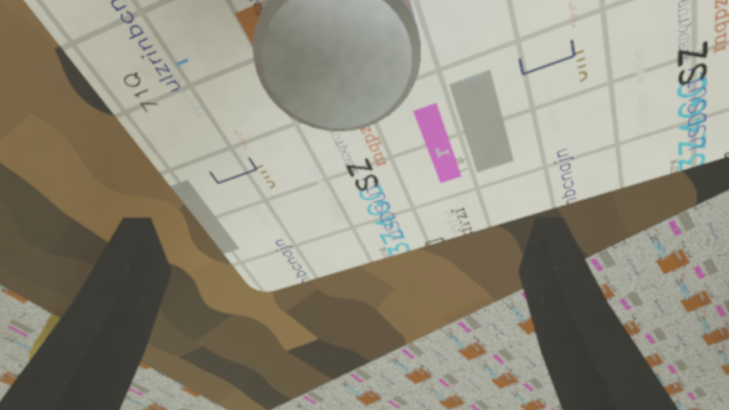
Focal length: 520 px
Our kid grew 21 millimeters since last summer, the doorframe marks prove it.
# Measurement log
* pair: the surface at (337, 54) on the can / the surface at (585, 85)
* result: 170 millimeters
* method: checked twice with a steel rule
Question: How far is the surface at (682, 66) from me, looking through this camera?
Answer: Approx. 270 millimeters.

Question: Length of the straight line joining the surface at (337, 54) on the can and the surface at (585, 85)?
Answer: 170 millimeters.

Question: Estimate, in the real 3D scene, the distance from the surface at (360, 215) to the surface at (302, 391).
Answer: Approx. 204 millimeters.

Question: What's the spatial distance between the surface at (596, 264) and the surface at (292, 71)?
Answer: Approx. 1431 millimeters.

